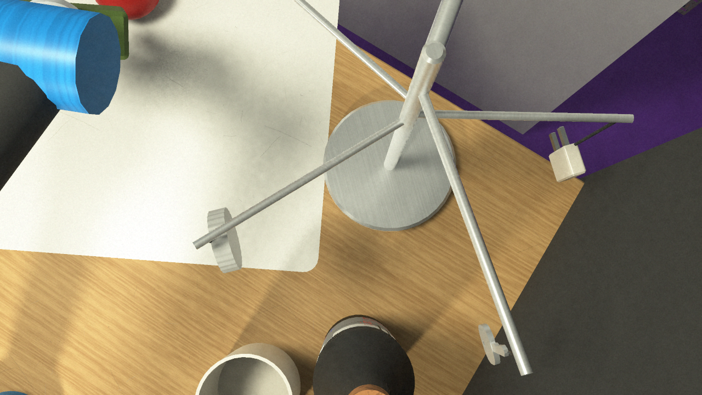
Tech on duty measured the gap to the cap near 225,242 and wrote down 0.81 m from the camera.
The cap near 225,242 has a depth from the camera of 0.81 m.
